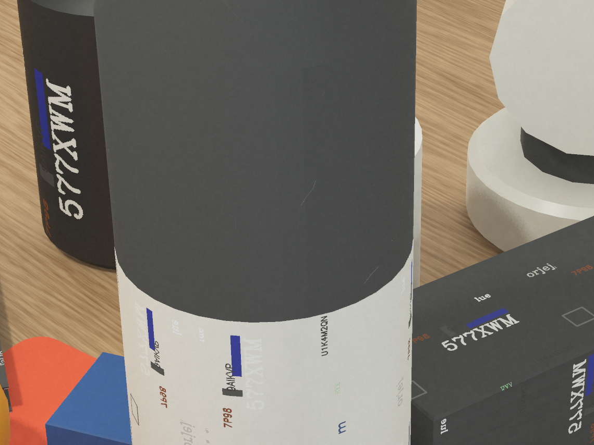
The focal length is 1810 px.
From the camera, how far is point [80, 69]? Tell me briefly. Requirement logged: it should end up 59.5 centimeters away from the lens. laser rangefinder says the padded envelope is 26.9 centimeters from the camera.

Somewhere near 74.7 centimeters.

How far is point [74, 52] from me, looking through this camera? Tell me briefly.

Roughly 74.4 centimeters from the viewpoint.

